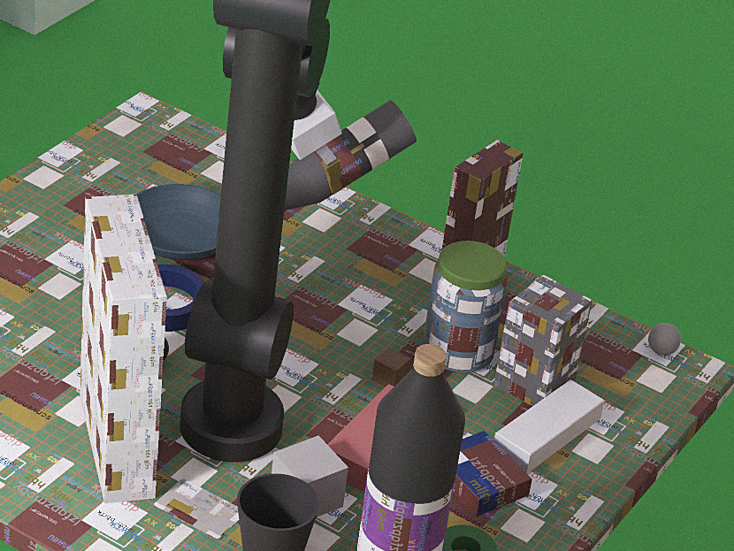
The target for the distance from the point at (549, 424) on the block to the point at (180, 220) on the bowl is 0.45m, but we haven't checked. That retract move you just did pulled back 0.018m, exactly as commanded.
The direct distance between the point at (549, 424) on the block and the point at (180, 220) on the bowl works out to 0.58m.
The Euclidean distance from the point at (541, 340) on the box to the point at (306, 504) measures 0.37m.
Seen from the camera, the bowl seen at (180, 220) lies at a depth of 2.67m.
